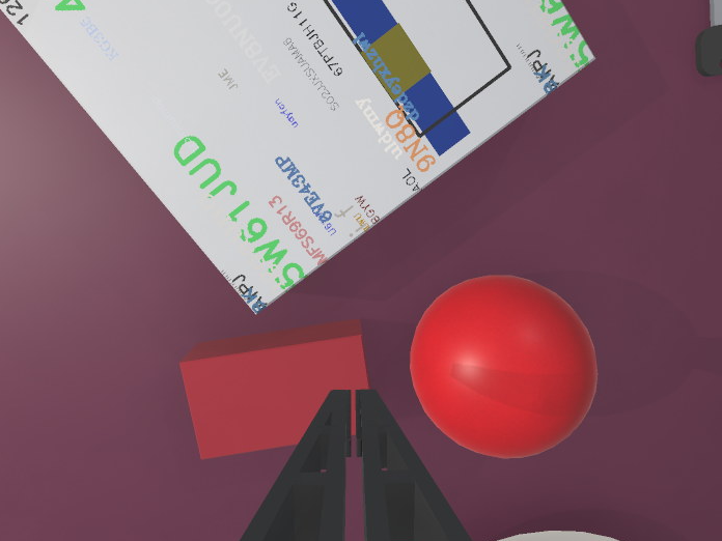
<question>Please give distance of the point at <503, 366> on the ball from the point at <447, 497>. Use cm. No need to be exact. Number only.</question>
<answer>11</answer>
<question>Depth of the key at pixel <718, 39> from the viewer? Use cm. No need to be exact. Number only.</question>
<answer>18</answer>
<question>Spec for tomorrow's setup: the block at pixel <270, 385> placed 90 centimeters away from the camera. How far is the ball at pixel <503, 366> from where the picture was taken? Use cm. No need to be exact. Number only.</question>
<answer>14</answer>
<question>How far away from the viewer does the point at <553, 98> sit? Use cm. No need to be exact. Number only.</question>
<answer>19</answer>
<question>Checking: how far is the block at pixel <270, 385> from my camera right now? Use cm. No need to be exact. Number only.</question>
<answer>18</answer>
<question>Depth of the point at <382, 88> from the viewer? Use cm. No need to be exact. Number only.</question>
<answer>14</answer>
